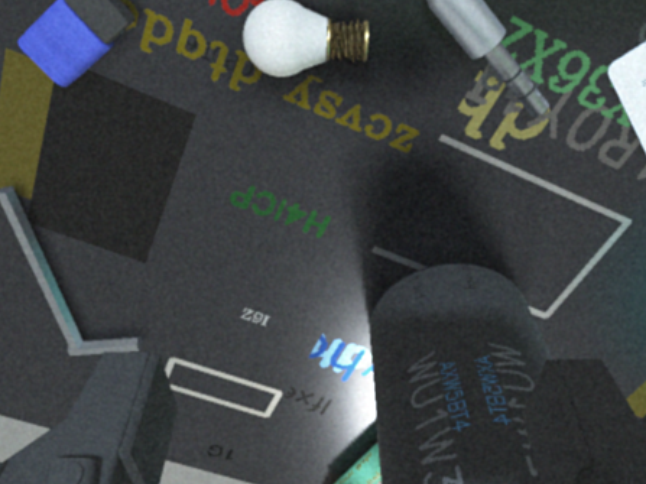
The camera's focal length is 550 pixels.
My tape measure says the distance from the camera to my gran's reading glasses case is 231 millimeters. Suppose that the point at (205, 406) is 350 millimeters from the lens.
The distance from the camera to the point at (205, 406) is 350 millimeters.
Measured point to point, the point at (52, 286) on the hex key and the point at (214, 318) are 86 millimeters apart.
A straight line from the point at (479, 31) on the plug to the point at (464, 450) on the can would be 154 millimeters long.
